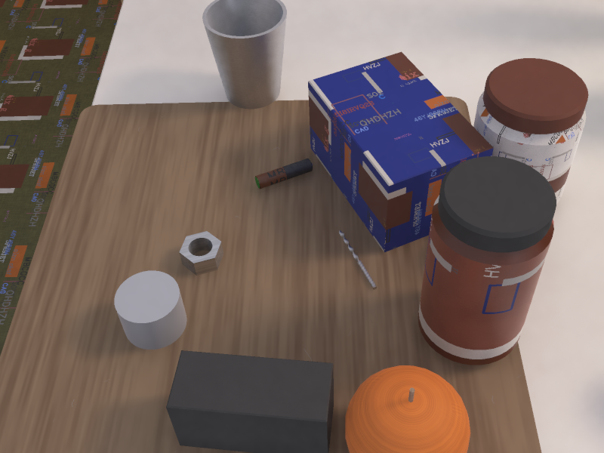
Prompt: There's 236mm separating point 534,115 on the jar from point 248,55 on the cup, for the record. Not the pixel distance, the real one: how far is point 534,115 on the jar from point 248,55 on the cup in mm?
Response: 236mm, going by the figure you gave.

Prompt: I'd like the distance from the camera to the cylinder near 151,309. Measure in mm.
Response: Depth: 470mm.

